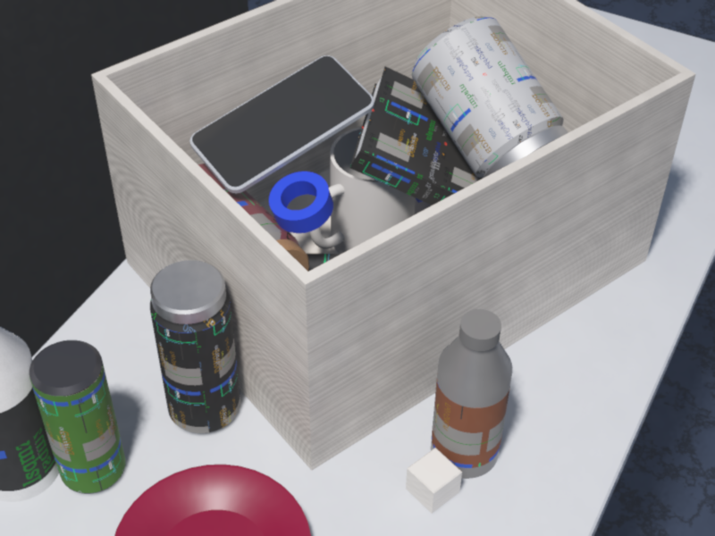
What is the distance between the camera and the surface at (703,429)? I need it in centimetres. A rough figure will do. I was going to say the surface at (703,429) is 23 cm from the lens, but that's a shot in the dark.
205

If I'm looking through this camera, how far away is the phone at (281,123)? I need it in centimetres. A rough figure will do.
101

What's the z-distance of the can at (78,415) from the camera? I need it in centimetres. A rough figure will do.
84

